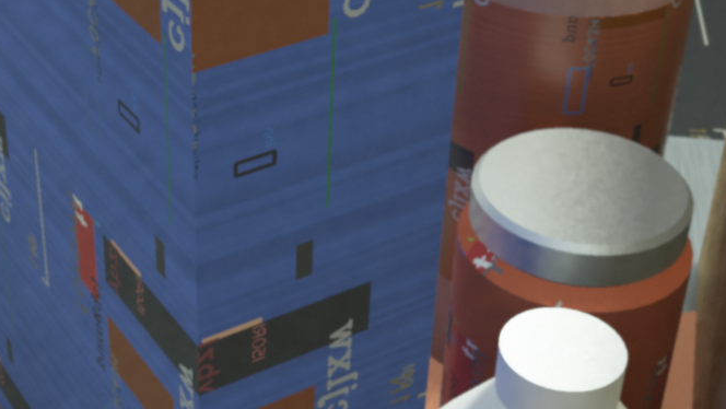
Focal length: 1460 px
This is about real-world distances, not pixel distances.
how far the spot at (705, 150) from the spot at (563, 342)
The 3D distance between the spot at (705, 150) and the spot at (563, 342) comes to 13.9 in.

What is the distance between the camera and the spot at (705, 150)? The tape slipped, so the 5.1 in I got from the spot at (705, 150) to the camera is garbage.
The distance between the lens and the spot at (705, 150) is 27.1 in.

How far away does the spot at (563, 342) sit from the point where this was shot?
The depth of the spot at (563, 342) is 14.1 in.

